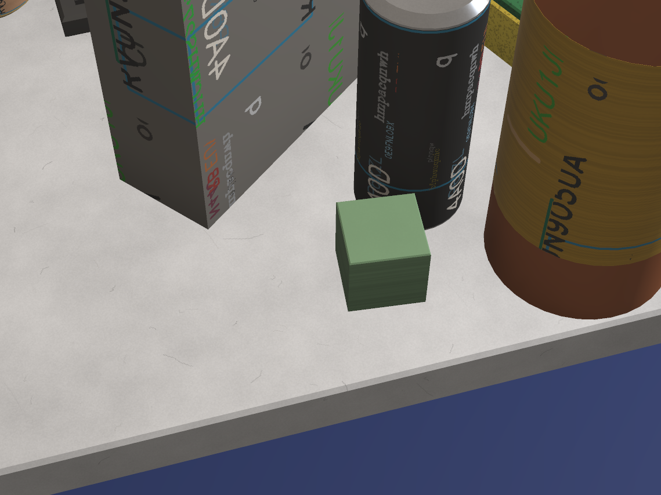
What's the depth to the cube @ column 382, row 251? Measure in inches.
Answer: Approximately 20.3 inches.
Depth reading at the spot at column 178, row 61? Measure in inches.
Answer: Approximately 19.1 inches.
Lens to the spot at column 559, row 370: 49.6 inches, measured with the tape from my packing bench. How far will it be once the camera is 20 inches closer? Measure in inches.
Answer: 29.6 inches.
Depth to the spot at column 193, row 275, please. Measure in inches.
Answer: Approximately 21.7 inches.
